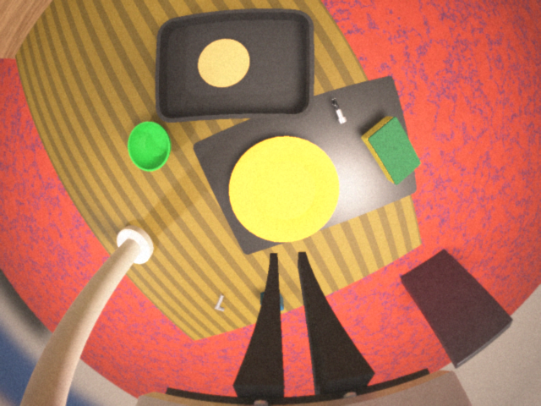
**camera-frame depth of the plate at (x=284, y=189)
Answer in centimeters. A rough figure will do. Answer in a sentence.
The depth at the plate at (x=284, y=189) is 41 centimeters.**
The z-distance from the camera to the plate at (x=284, y=189) is 41 centimeters.

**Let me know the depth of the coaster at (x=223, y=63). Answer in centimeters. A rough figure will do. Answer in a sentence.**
The coaster at (x=223, y=63) sits 33 centimeters from the camera.

